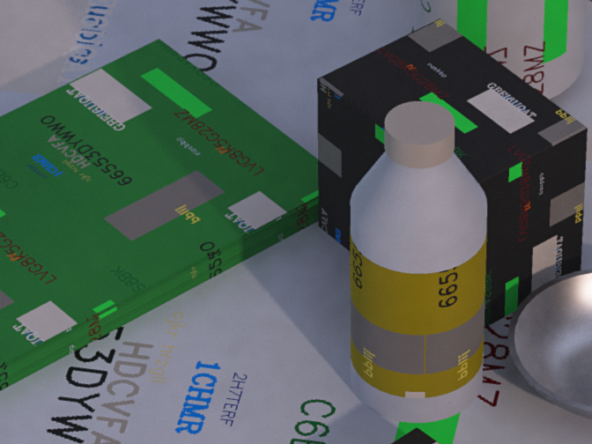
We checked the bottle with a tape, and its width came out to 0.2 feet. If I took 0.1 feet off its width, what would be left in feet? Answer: 0.1 feet
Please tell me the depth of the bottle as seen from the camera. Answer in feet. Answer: 6 feet
